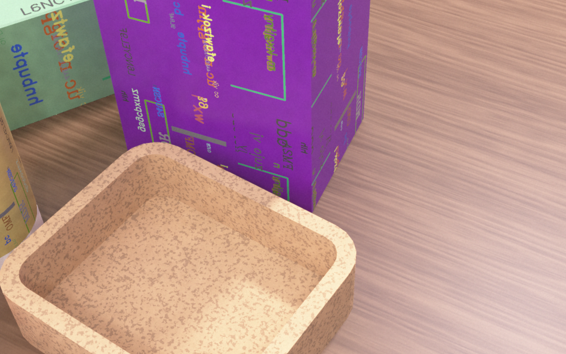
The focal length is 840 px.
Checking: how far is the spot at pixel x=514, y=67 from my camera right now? Approximately 43.8 centimetres
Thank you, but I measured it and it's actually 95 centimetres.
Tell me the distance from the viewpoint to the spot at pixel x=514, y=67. 95 centimetres
